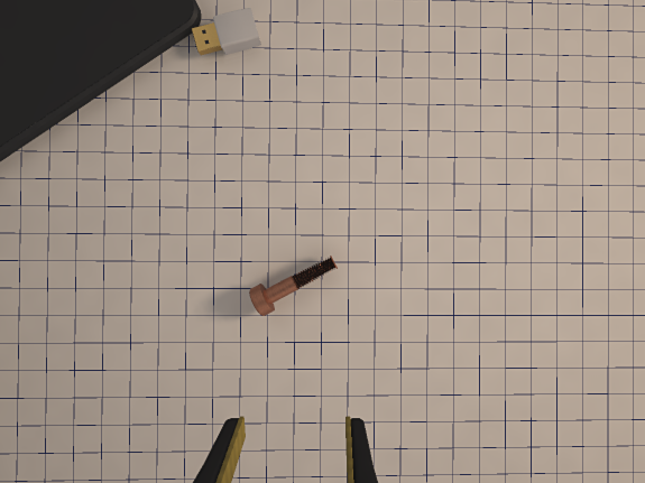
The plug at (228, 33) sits 17.8 centimetres from the camera.
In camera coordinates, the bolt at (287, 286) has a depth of 17.8 centimetres.
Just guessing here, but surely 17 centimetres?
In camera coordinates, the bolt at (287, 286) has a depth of 17.8 centimetres.
